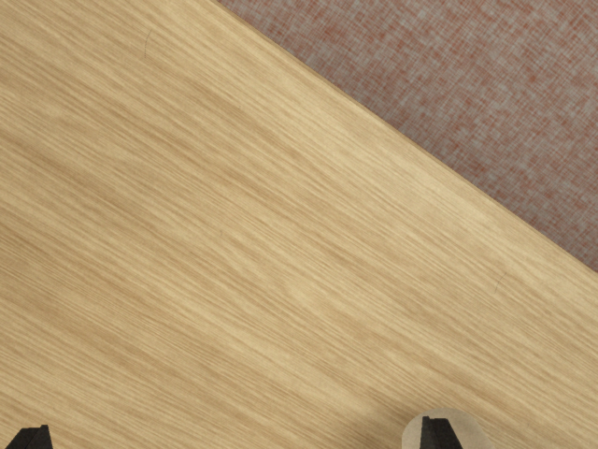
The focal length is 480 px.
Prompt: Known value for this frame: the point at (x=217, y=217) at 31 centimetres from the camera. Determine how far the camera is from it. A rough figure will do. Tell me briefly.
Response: Depth: 31 centimetres.

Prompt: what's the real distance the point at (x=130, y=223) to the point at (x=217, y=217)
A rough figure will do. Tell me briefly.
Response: 6 centimetres

